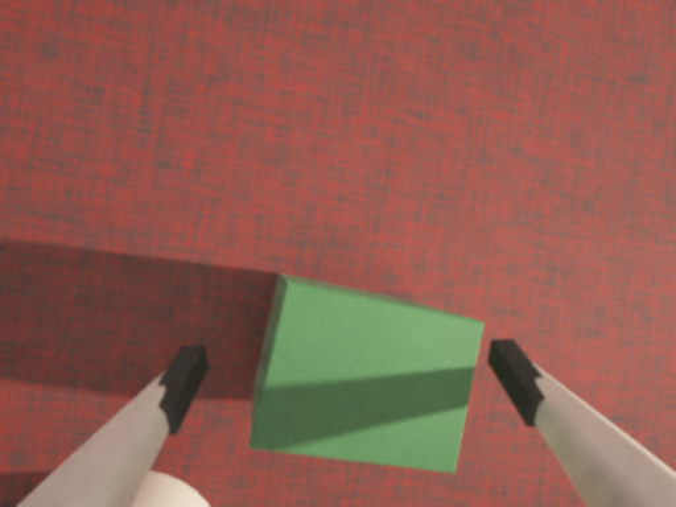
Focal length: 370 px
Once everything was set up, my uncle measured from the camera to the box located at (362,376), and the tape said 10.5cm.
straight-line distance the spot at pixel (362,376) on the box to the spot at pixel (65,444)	12cm
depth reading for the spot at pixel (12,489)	13.4cm
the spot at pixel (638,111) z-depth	19cm
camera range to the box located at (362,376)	10.5cm
